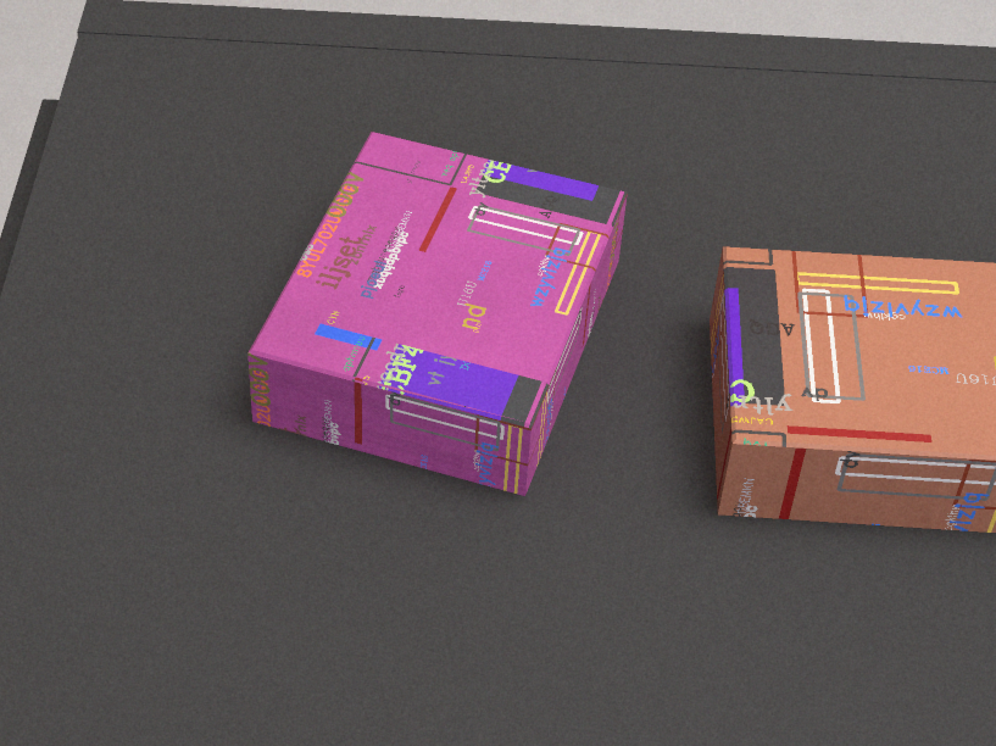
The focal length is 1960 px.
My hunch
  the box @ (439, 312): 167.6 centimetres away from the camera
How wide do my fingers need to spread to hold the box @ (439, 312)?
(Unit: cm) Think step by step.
Distance from the camera ≈ 49.3 cm
Edge pixels: (295, 267), (584, 346)
Span in the image = √((584 − 295)² + (346 − 267)²) = 300 px
True span = distance from the camera × span in the image ÷ focal length = 49.3 × 300 ÷ 1960 = 7.5 cm
